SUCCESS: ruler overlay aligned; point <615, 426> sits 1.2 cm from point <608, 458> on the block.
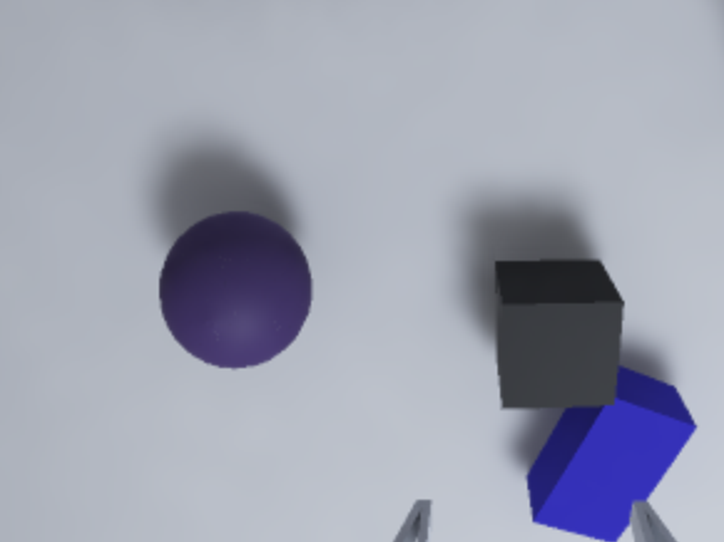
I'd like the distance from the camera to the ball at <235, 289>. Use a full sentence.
The camera is separated from the ball at <235, 289> by 15.6 cm.
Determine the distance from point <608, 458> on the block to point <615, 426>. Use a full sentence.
A string stretched from point <608, 458> on the block to point <615, 426> would measure 1.2 cm.
